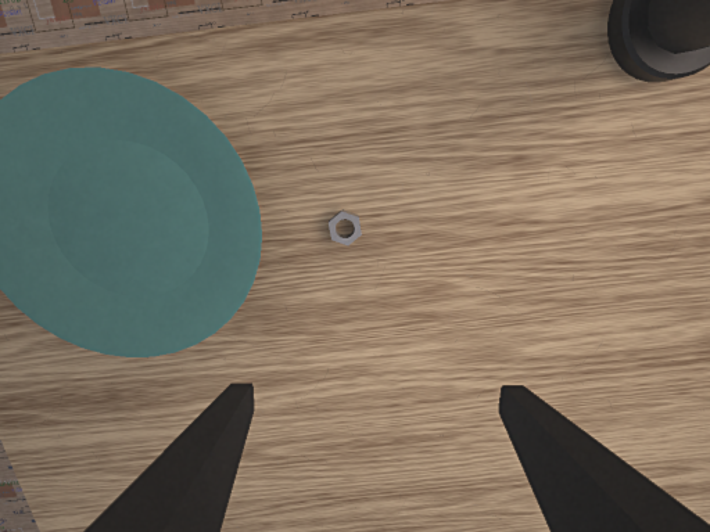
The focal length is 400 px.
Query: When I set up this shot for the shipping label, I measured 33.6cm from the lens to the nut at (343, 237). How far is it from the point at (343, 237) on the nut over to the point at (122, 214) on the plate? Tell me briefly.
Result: Straight line: 18.7cm.
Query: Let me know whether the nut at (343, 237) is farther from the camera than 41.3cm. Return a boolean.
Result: False
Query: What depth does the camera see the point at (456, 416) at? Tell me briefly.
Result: 40cm.
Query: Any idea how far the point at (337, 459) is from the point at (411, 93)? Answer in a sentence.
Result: I get 35.7cm.
